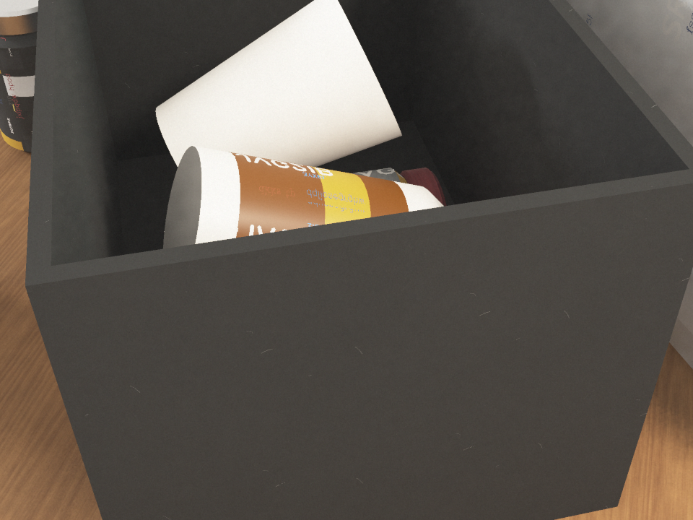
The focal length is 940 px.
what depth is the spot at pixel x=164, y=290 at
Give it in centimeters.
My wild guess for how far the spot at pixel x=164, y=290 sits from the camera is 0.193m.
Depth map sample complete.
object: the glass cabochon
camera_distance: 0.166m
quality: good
Close to 25.9 cm.
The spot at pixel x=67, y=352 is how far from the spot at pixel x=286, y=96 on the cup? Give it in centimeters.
approx 17.5 cm
